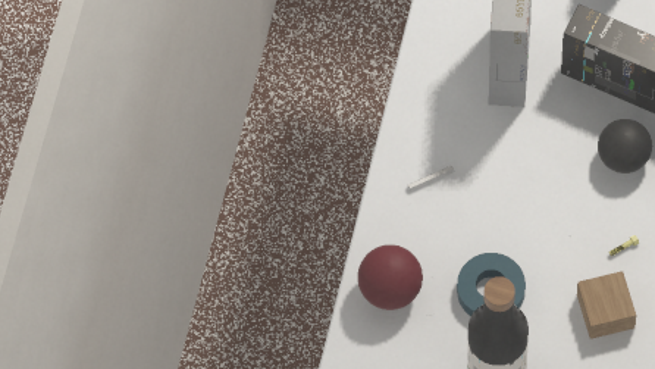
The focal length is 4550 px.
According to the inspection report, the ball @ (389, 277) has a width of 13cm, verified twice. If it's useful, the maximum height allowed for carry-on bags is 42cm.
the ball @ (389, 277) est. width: 13cm.
